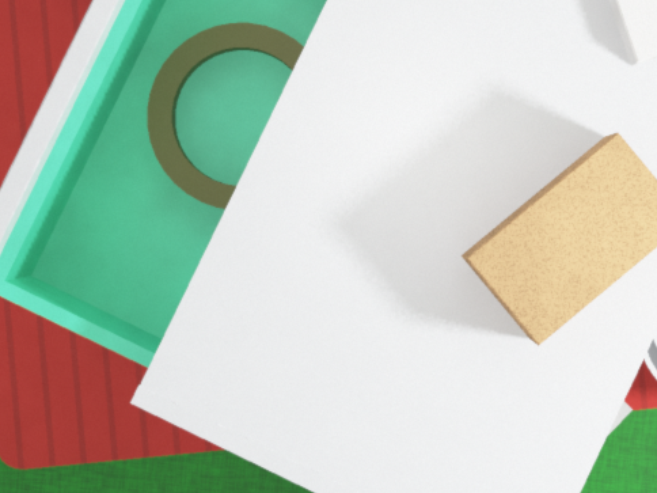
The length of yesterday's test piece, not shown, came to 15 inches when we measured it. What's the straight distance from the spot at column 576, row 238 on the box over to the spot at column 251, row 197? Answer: roughly 6.7 inches
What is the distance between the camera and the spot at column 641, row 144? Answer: roughly 45.7 inches
